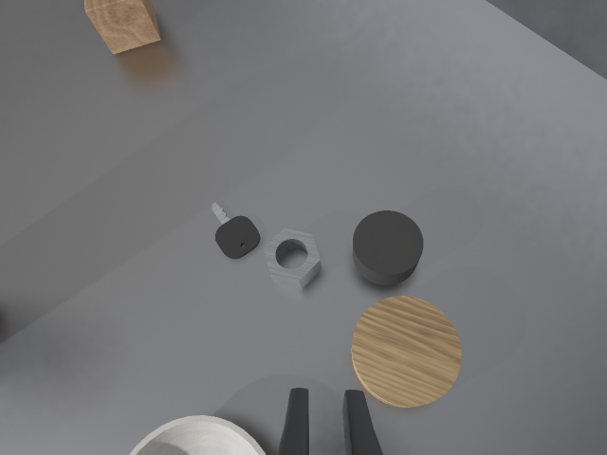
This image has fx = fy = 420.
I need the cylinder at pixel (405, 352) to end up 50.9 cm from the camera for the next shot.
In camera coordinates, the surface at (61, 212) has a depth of 31 cm.
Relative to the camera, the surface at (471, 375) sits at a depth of 23.5 cm.
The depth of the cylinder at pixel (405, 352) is 22.4 cm.
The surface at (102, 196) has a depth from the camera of 31.3 cm.
